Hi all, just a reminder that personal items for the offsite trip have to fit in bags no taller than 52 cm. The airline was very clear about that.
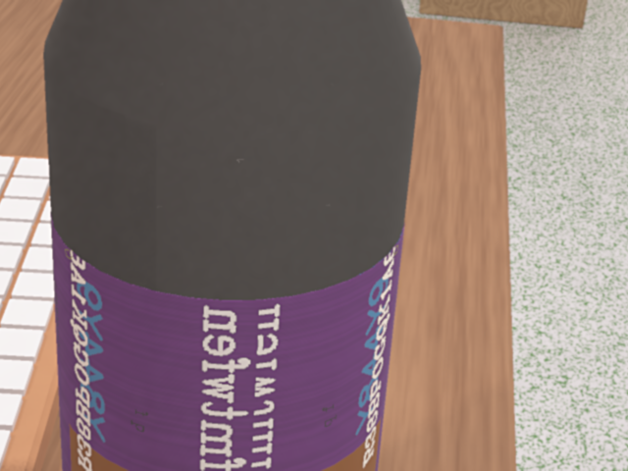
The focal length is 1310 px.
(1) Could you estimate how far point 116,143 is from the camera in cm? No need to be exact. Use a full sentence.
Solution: The camera is separated from point 116,143 by 24 cm.
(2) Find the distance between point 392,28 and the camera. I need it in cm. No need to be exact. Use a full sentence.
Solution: In camera coordinates, point 392,28 has a depth of 25 cm.
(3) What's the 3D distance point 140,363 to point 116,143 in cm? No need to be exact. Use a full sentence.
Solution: A string stretched from point 140,363 to point 116,143 would measure 5 cm.
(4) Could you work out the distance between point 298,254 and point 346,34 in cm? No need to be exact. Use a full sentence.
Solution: Measured in 3D, the distance from point 298,254 to point 346,34 is 4 cm.
